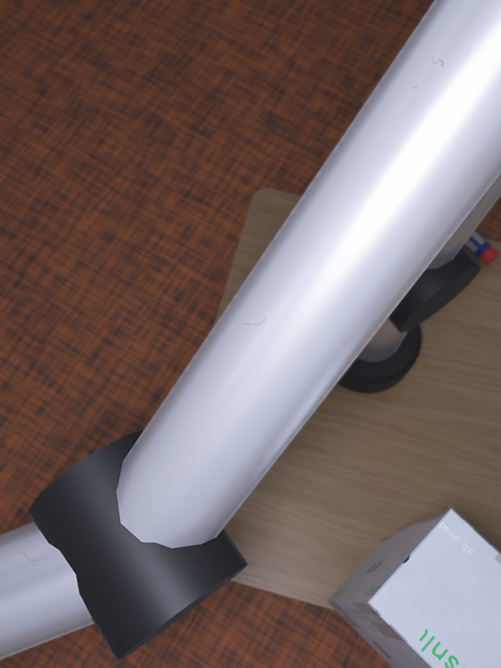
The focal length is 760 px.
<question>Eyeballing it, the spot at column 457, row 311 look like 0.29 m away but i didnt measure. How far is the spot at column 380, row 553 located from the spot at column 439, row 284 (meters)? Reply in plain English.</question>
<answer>~0.18 m</answer>
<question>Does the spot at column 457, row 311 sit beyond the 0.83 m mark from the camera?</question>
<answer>no</answer>
